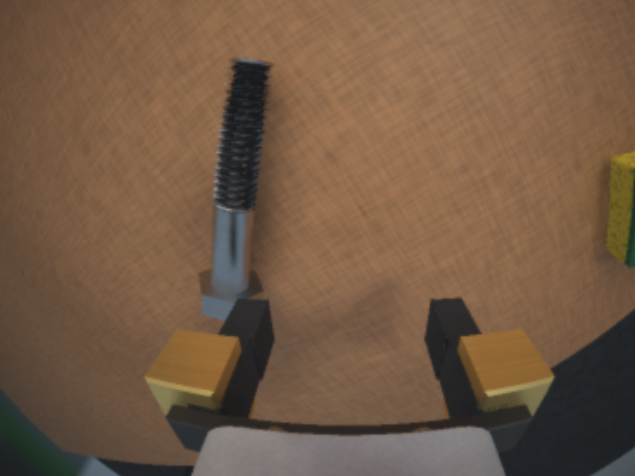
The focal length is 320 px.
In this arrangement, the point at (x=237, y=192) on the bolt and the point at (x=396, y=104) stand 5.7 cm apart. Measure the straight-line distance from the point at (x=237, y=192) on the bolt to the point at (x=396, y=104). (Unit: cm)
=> 5.7 cm
